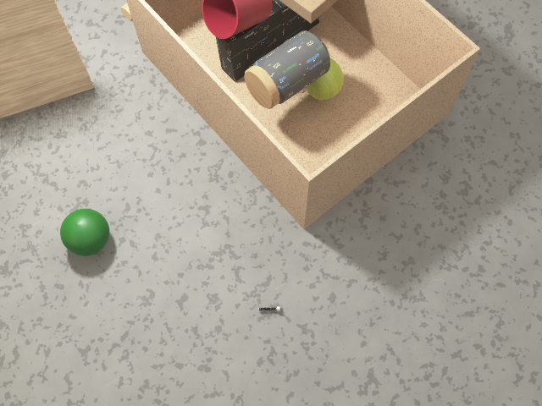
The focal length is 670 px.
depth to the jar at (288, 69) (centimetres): 92
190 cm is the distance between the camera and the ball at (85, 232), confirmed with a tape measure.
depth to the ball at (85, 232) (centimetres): 190
